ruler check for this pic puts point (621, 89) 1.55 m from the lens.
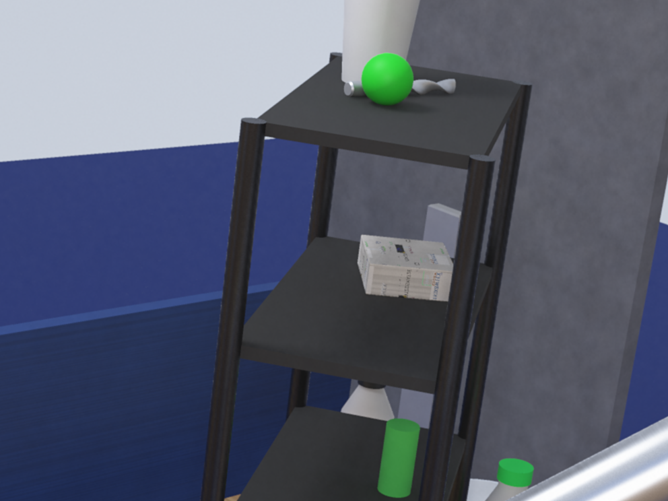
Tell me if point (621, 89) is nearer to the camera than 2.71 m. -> yes
